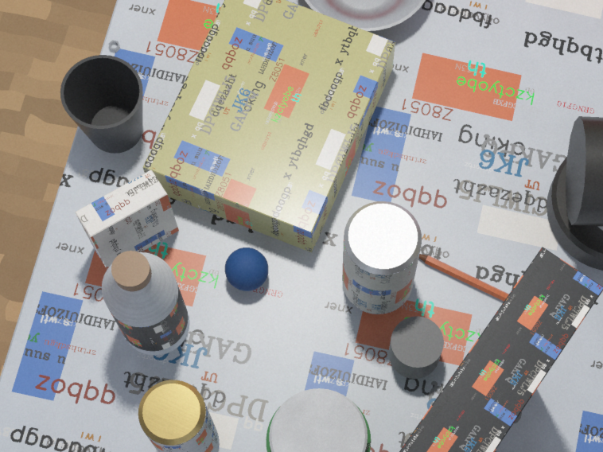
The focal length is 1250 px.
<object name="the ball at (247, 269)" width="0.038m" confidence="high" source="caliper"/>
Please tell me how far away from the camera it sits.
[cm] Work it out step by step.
Actual size = 3.8 cm (given)
Edges: (231, 254), (261, 284)
Size in the image = √((261 - 231)² + (284 - 254)²) = 42 px
Depth = focal length × actual size / size in the image = 1250 × 3.8 / 42 = 113.1 cm
